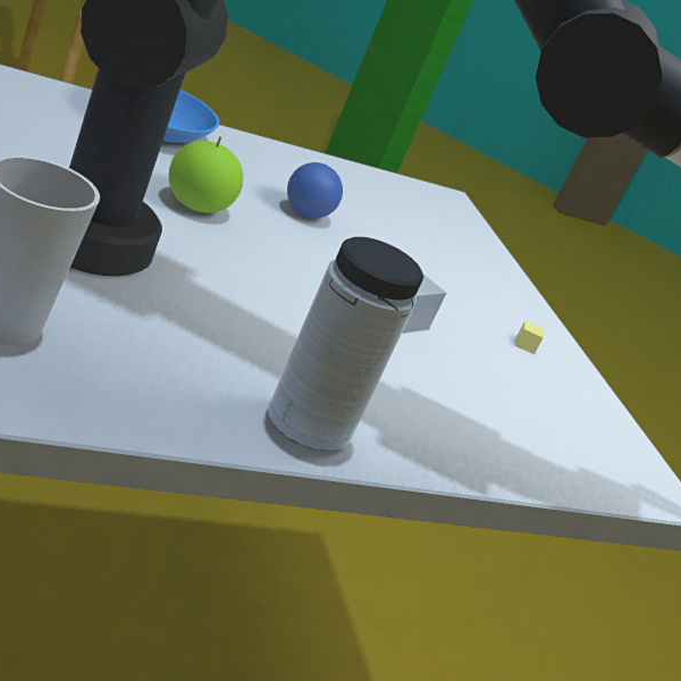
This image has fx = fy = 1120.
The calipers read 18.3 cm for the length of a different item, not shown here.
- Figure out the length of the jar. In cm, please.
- I make the jar about 15.3 cm.
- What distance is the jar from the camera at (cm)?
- About 75 cm from the camera.
